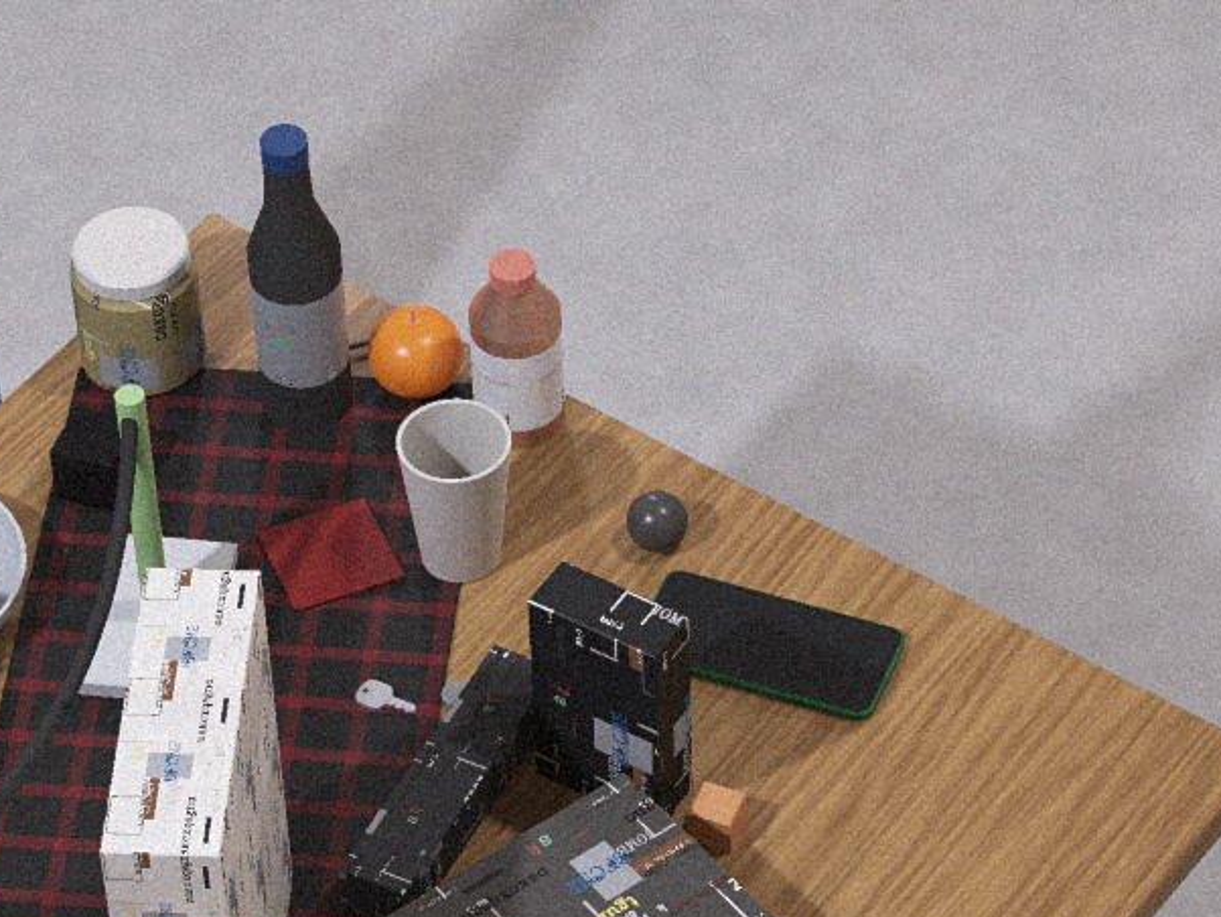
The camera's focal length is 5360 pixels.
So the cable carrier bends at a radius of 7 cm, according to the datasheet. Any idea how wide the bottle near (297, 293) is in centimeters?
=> 6
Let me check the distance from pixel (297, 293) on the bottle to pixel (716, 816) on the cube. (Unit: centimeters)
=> 45
